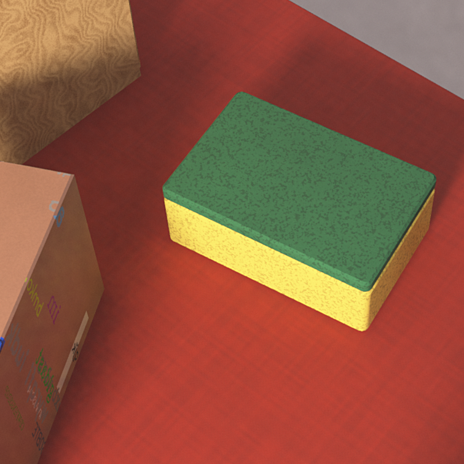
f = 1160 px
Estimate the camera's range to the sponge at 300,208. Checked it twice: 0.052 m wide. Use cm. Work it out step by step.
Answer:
Physical size ≈ 5.2 cm, as given
Edge pixels: (259, 282), (332, 130)
Size in the image = √((332 − 259)² + (282 − 130)²) = 169 px
Depth = focal length × physical size / size in the image = 1160 × 5.2 / 169 = 35.7 cm
